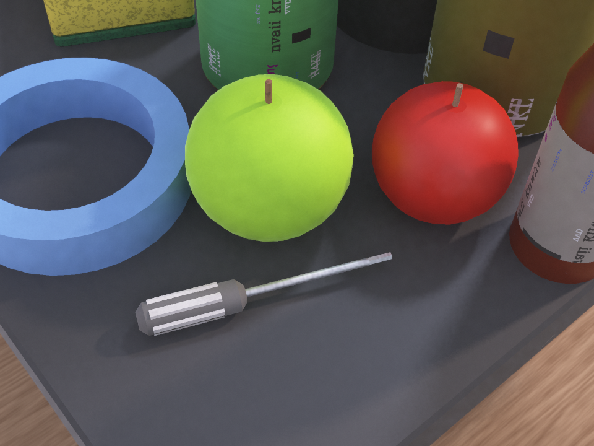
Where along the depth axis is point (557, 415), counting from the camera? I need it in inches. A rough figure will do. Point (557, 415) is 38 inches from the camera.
38 inches.
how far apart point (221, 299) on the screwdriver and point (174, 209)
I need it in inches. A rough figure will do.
~2 inches.
